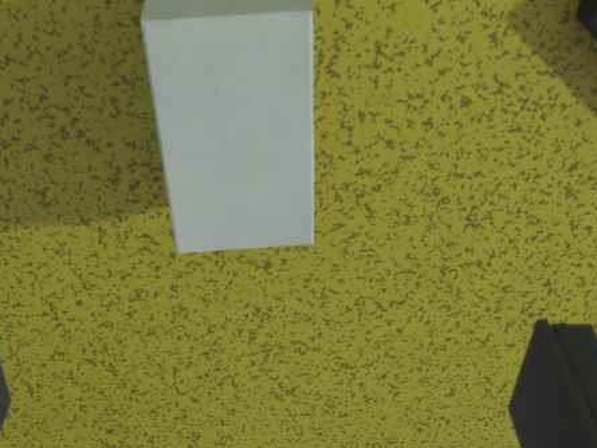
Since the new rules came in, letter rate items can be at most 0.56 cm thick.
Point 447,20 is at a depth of 23 cm.
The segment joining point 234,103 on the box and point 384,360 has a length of 17 cm.
